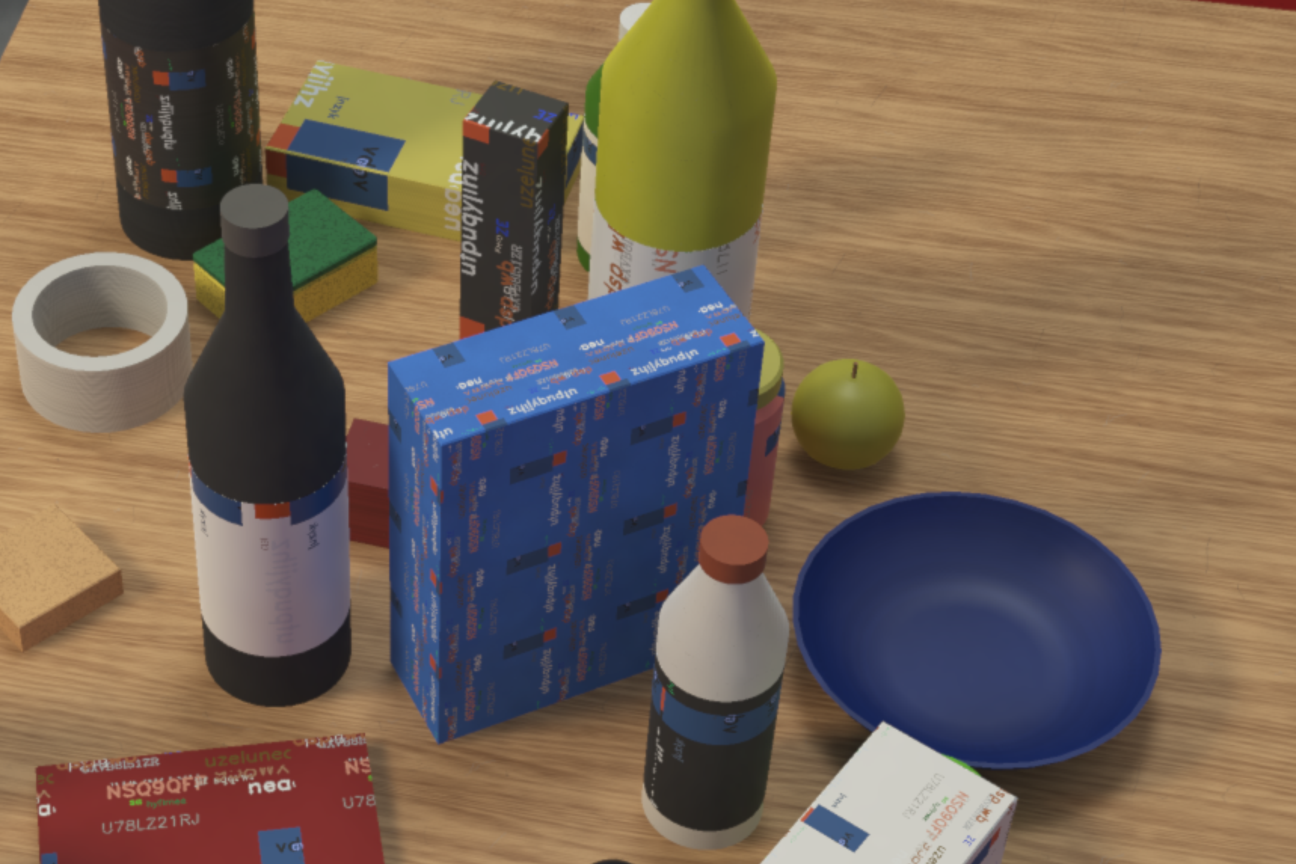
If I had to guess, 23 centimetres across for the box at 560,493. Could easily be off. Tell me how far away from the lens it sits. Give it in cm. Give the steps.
Real size ≈ 18.2 cm
Opposite edges: (389, 560), (750, 449)
Apparent size = sqrt((750 - 389)^2 + (560 - 449)^2) = 378 px
Focal length ≈ 2730 px
Distance = focal length * real size / apparent size = 2730 * 18.2 / 378 = 131.4 cm
